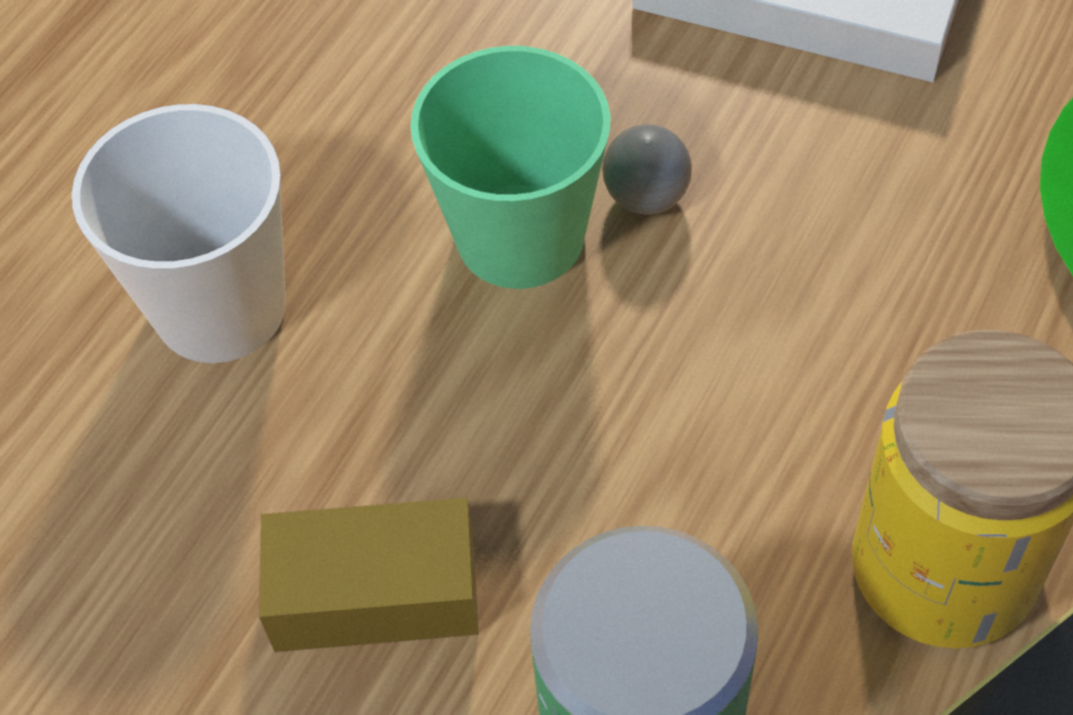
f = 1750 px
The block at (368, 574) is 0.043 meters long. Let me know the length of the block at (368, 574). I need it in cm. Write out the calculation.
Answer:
Actual span = 4.3 cm, as given
So the length is 4.3 cm.
